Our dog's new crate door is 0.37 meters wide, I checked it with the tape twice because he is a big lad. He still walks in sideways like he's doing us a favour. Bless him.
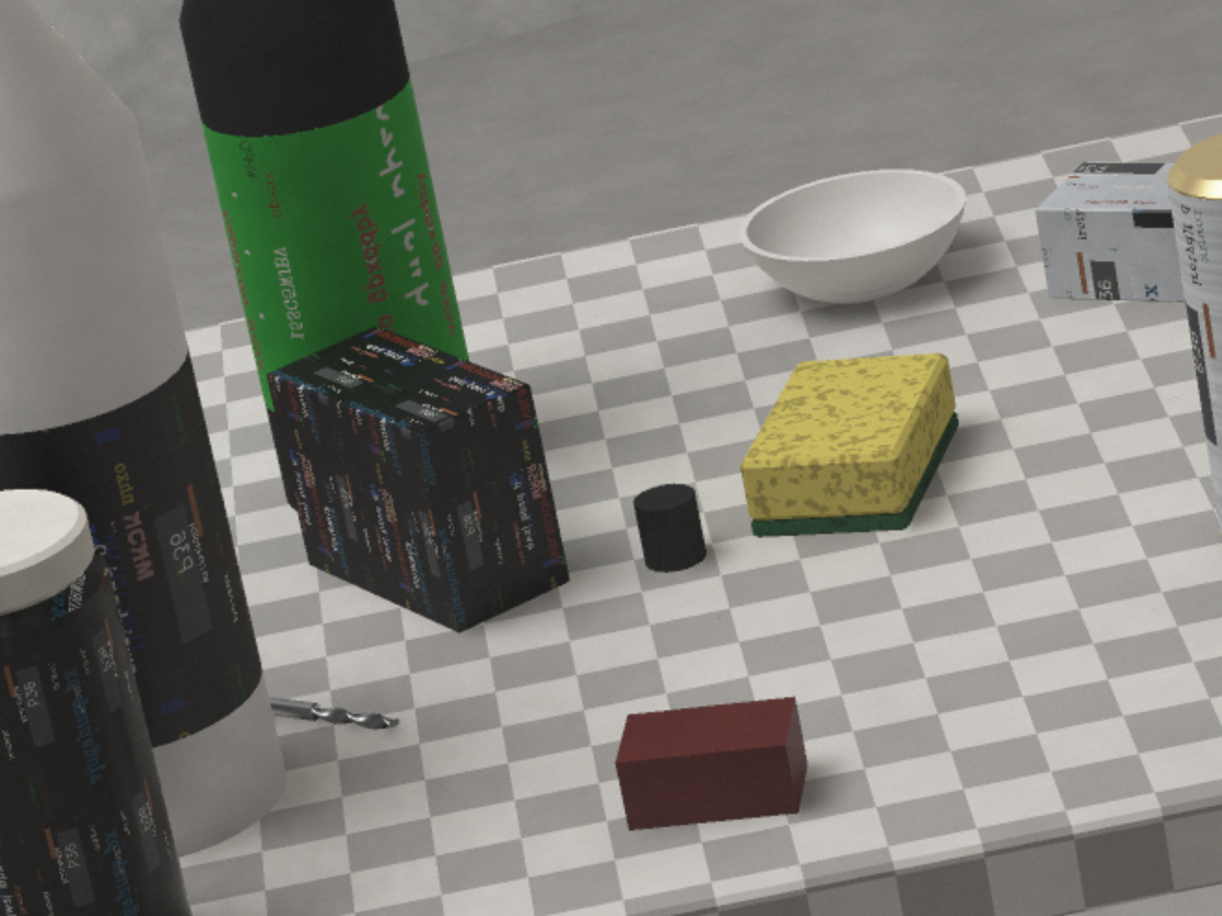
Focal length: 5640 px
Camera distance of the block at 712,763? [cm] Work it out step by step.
Actual size: about 3.7 cm
Edges: (706, 707), (717, 820)
Apparent size = sqrt((717 - 706)^2 + (820 - 707)^2) = 114 px
Depth = focal length * actual size / apparent size = 5640 * 3.7 / 114 = 183.1 cm
